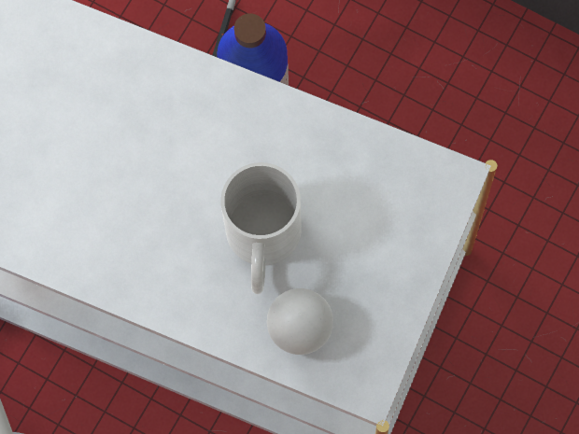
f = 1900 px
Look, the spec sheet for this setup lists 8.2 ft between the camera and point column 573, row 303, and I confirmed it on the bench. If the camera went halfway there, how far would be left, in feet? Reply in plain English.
It works out to 4.1 ft.
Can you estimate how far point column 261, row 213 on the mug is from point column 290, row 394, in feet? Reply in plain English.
Straight-line distance, point column 261, row 213 on the mug to point column 290, row 394: 0.8 ft.
